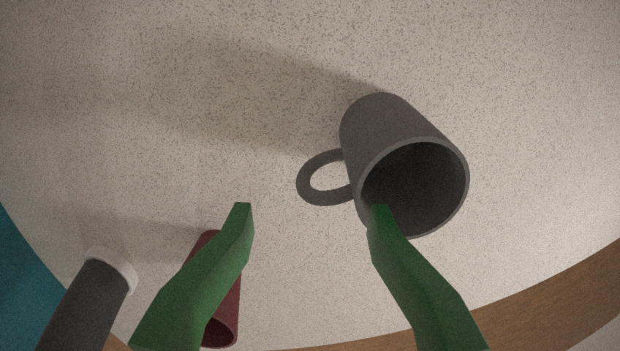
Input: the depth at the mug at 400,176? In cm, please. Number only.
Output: 22.7
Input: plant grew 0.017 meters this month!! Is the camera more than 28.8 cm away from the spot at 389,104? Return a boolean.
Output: false
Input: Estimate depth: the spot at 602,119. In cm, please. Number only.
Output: 21.7
